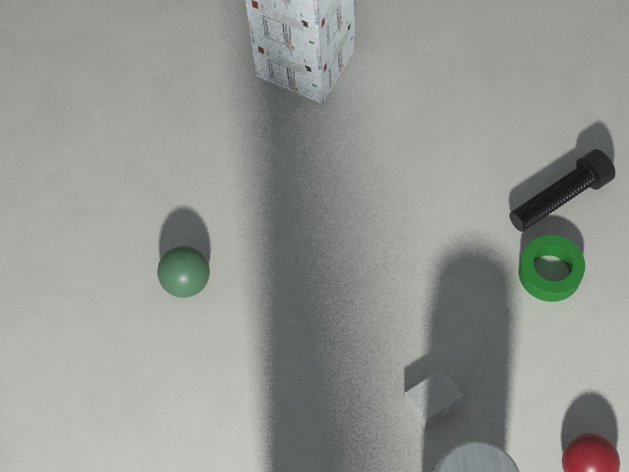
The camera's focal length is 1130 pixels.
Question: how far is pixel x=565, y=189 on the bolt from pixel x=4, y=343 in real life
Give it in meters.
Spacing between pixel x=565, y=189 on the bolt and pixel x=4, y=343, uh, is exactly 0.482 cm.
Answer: That 0.482 cm doesn't fit this picture. I'd estimate 0.482 m.

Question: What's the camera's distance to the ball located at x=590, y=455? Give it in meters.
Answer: approx. 0.824 m

